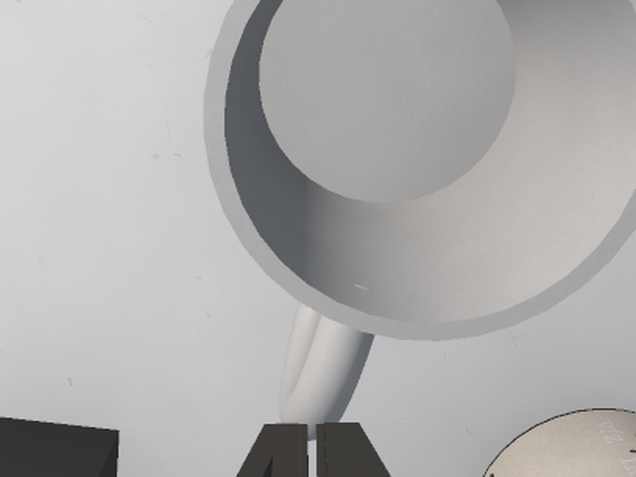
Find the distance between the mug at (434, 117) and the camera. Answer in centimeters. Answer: I'd estimate 17.5 centimetres.
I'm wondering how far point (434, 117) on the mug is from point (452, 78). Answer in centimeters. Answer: About 1 centimetre.
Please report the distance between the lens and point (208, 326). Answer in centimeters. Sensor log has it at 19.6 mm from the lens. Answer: It looks closer to 19.6 centimetres, so I'd double-check that 19.6 mm.
